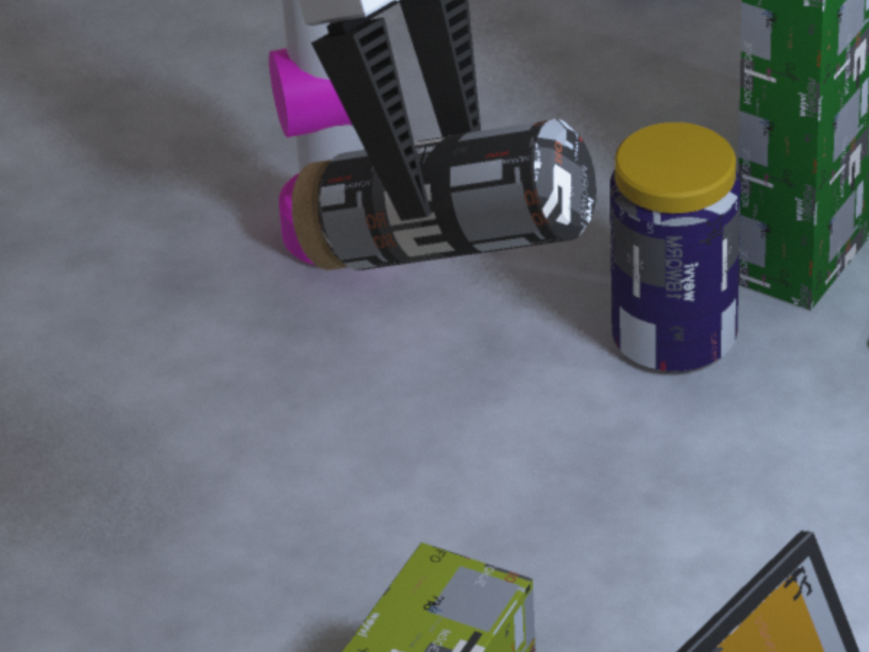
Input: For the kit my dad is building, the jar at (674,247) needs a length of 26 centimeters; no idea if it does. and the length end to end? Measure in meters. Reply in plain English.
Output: I make the jar at (674,247) about 0.15 metres.
